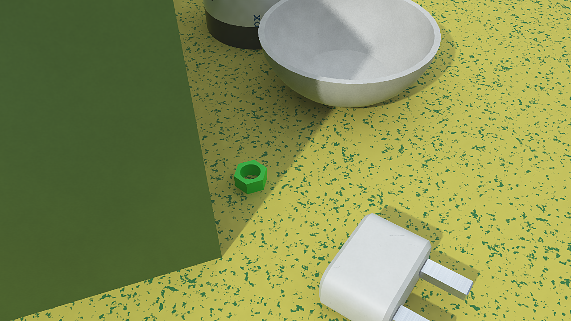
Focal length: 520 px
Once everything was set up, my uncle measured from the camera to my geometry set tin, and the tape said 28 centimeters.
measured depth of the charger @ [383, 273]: 17 centimeters
